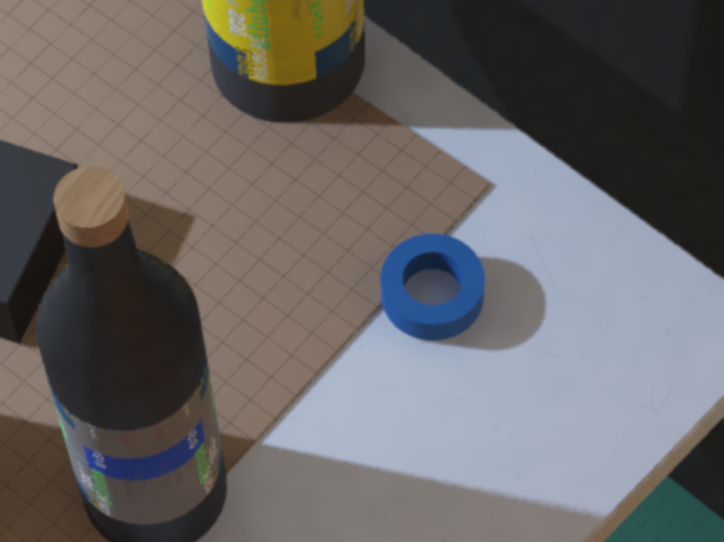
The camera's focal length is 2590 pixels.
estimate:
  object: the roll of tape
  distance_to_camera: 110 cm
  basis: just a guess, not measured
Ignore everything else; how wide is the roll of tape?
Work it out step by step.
Depth ≈ 137.1 cm
Edges: (381, 287), (483, 287)
Apparent size = 483 − 381 = 102 px
Physical size = depth × apparent size ÷ focal length = 137.1 × 102 ÷ 2590 = 5.4 cm
